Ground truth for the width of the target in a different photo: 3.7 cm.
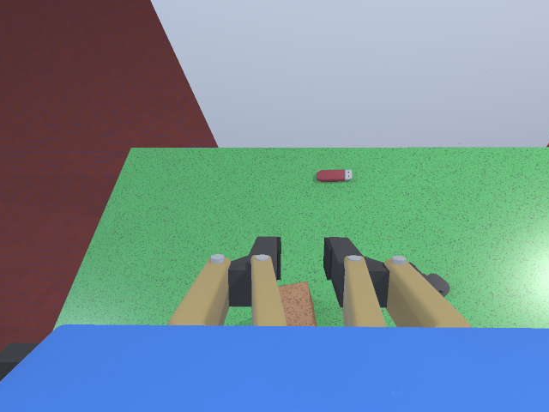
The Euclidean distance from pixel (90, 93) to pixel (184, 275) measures 212.7 cm.
